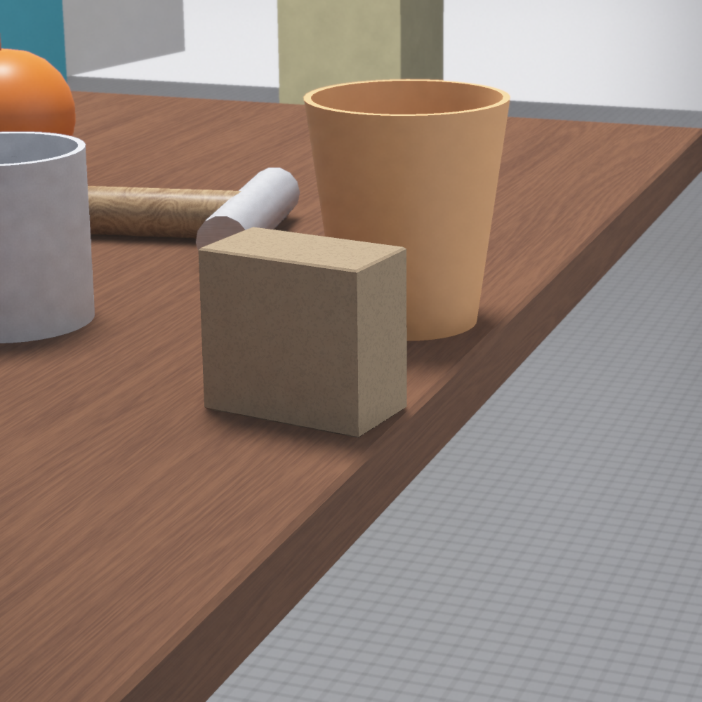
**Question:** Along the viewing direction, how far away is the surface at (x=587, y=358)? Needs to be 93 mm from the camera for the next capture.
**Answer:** about 3052 mm

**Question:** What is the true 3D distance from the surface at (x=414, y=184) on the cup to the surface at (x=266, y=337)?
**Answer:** about 111 mm

